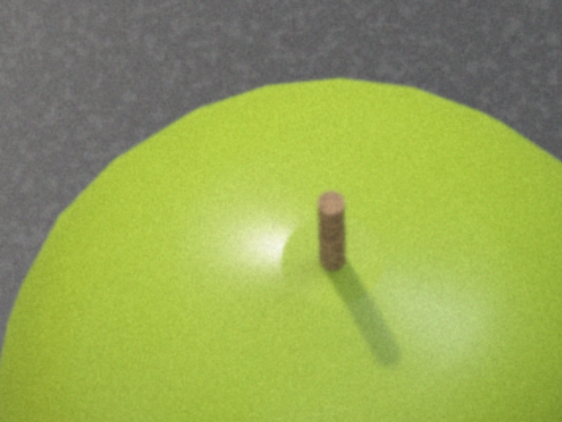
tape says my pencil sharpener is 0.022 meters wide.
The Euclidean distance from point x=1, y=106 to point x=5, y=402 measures 0.073 meters.
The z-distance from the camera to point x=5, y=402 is 0.432 meters.
